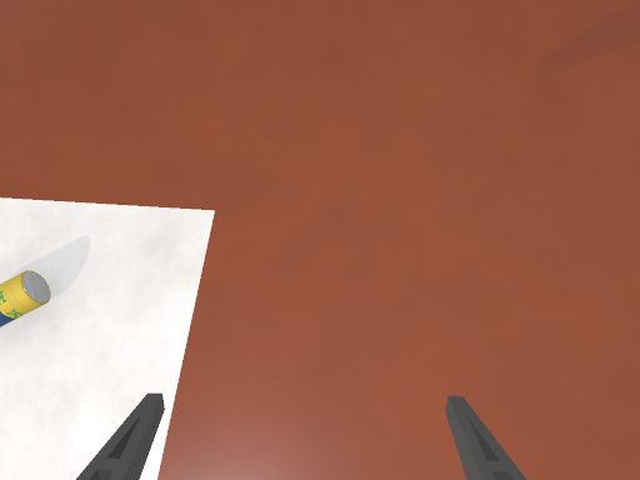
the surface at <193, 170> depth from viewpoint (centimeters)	33
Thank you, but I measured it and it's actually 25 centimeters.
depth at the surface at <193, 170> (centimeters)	25
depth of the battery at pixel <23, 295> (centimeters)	23
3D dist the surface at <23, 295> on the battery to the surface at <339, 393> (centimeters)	16
